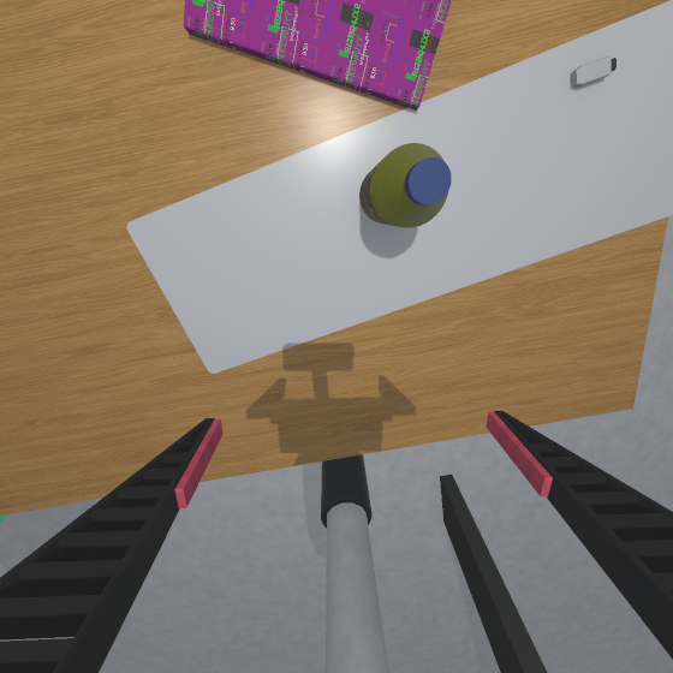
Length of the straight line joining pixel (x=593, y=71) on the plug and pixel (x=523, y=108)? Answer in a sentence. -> As the crow flies, pixel (x=593, y=71) on the plug to pixel (x=523, y=108) is 6.9cm.
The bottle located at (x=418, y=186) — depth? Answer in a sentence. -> Along the camera's viewing axis, the bottle located at (x=418, y=186) is 22.3cm out.
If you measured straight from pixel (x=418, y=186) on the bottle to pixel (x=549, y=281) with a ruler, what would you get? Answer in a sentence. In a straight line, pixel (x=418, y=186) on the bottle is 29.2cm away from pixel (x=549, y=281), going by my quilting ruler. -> Going straight from pixel (x=418, y=186) on the bottle to pixel (x=549, y=281) covers 29.2cm.
